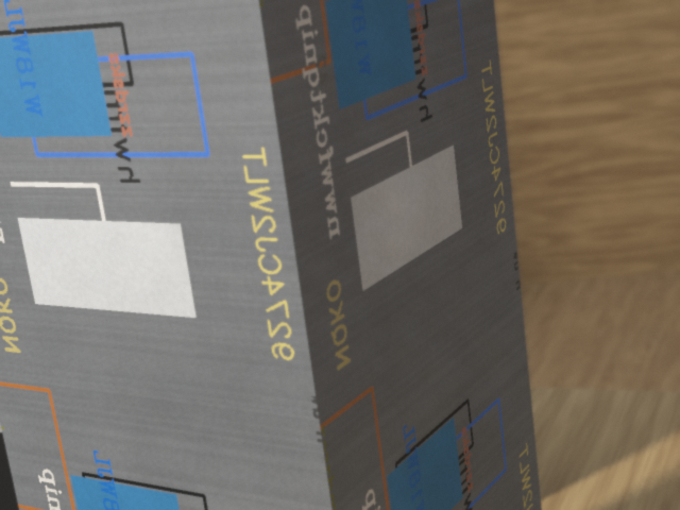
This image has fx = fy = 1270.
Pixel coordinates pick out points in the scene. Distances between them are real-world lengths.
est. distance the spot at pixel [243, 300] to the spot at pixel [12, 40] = 5.6 centimetres
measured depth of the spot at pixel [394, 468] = 21.2 centimetres
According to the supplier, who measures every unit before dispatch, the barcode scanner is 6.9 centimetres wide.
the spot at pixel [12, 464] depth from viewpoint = 23.5 centimetres
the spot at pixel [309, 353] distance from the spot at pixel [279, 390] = 0.9 centimetres
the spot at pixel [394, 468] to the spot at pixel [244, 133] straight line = 6.5 centimetres
